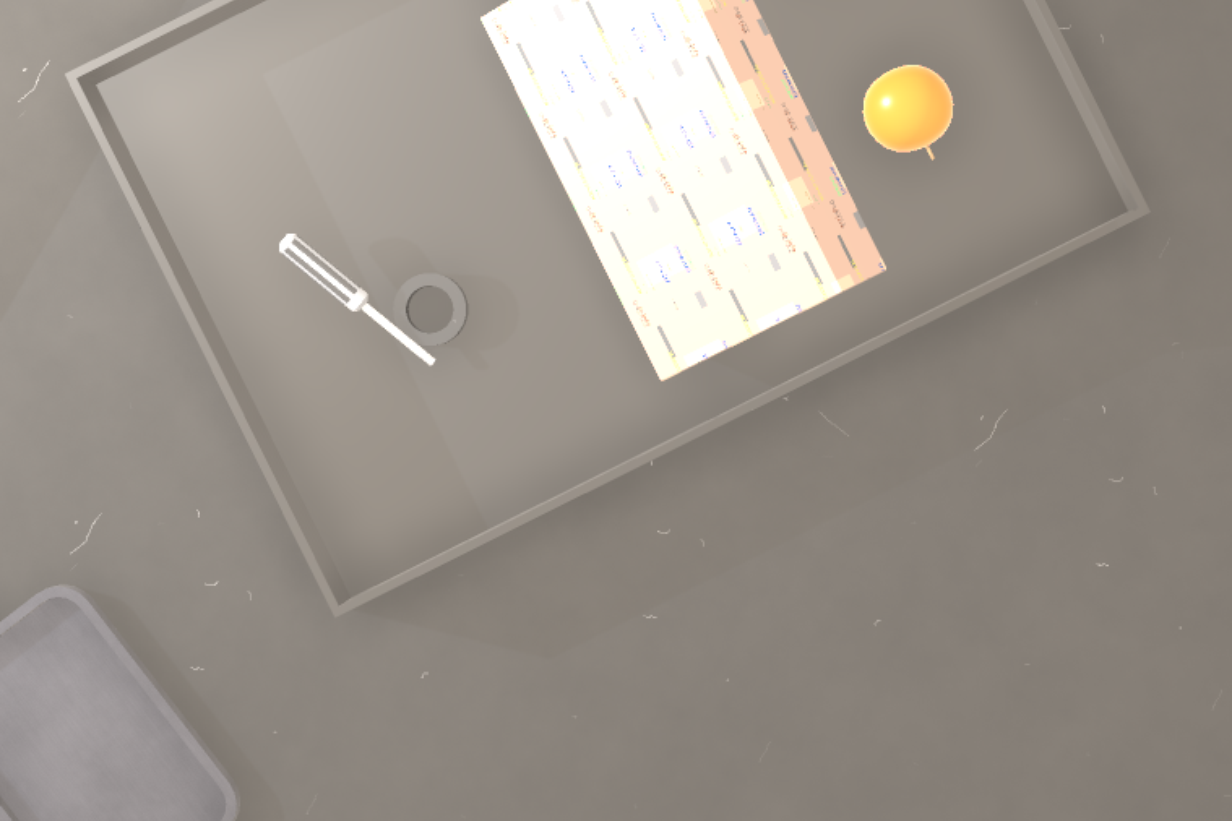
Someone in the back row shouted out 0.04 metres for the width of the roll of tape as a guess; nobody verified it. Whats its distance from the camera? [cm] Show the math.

Actual size ≈ 5.0 cm
Edges: (393, 309), (468, 309)
Size in the image = 468 - 393 = 75 px
Focal length ≈ 3750 px
Distance = focal length × actual size / size in the image = 3750 × 5.0 / 75 = 250.0 cm
